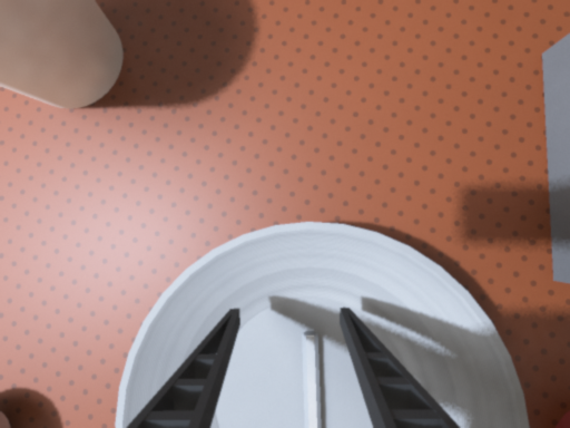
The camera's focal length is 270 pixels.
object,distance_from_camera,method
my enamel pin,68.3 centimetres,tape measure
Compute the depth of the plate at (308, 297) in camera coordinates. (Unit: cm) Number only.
12.8
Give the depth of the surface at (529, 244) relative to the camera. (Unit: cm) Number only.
12.8
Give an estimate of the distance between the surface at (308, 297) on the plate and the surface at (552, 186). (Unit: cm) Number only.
12.7
